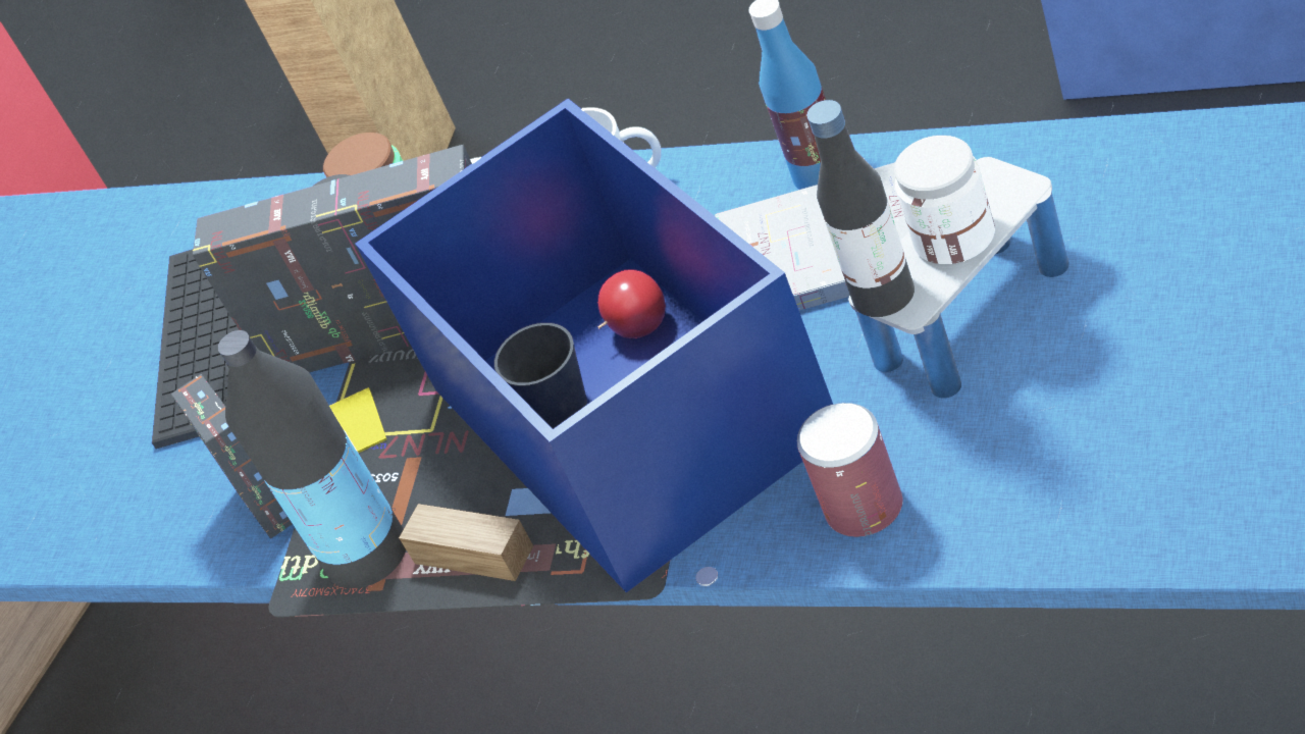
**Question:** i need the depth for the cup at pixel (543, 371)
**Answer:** 2.3 m.

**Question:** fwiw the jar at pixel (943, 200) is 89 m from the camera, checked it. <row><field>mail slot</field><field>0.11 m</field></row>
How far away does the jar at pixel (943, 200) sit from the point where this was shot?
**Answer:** That 89 m doesn't fit this picture. I'd estimate 2.07 m.

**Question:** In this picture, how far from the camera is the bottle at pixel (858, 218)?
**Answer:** 2.02 m.

